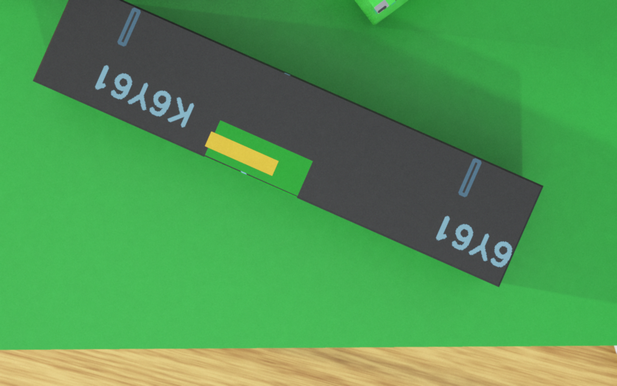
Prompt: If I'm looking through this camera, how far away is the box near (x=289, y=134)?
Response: 410 millimetres.

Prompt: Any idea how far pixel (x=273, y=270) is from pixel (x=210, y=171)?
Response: 51 millimetres.

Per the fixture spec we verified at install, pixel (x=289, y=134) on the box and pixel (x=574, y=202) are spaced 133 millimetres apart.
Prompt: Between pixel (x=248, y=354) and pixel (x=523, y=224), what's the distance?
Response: 328 millimetres.

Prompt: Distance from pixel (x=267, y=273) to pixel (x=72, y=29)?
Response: 132 millimetres.

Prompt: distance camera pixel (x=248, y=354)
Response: 698 millimetres.

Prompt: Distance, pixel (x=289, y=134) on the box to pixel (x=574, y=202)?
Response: 133 millimetres.

